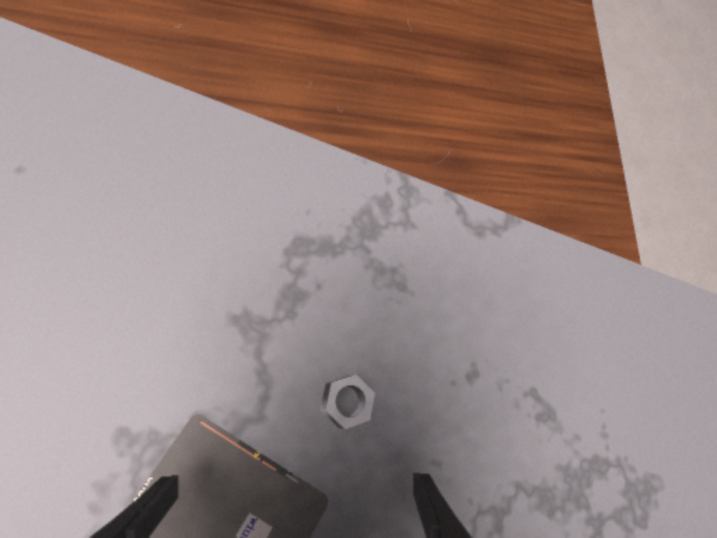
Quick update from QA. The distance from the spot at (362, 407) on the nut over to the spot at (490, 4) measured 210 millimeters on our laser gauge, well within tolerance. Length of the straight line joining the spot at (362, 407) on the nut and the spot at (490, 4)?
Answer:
It comes to 210 millimeters.
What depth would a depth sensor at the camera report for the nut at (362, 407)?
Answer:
180 millimeters.
